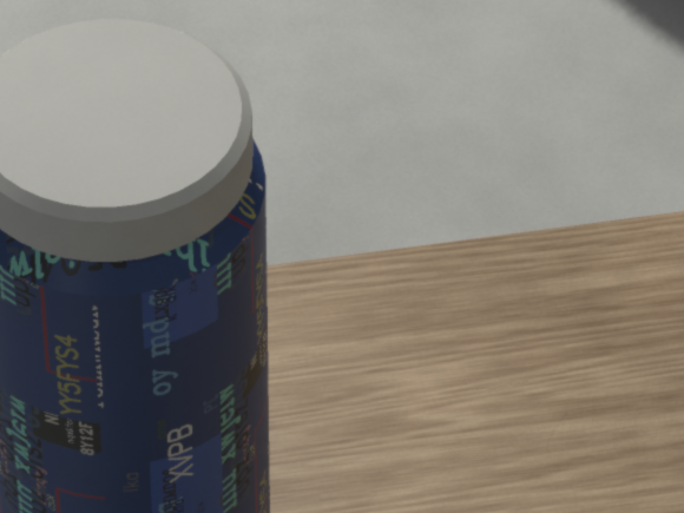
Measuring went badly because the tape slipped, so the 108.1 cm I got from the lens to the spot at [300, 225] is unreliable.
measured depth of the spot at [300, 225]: 92 cm.
